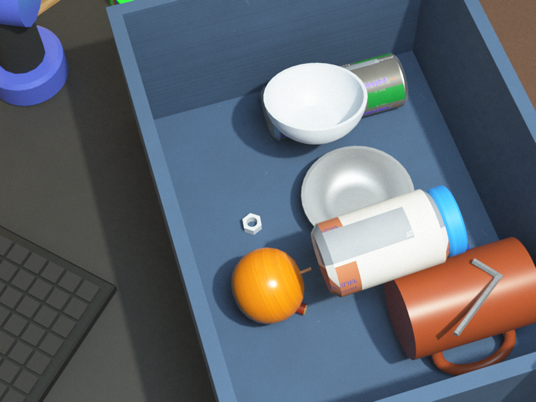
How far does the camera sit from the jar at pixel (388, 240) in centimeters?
Approximately 78.4 cm.
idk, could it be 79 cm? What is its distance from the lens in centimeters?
Approximately 78.4 cm.
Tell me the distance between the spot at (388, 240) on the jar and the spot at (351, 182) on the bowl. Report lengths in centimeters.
Approximately 18.1 cm.
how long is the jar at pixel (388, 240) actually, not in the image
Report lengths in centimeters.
Approximately 11.8 cm.
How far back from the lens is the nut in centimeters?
Approximately 94.1 cm.
